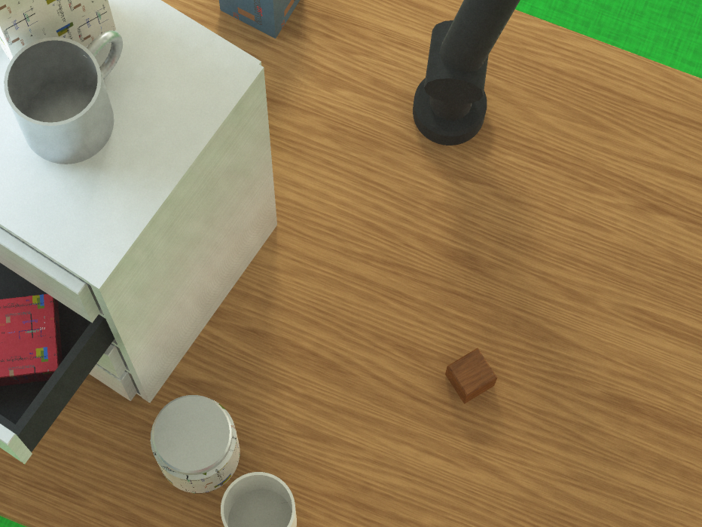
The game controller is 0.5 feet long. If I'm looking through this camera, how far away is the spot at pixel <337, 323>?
about 5.9 feet
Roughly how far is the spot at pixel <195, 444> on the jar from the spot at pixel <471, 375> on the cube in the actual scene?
about 1 foot
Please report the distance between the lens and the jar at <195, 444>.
about 5.4 feet
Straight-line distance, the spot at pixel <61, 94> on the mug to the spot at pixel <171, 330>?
about 1.1 feet
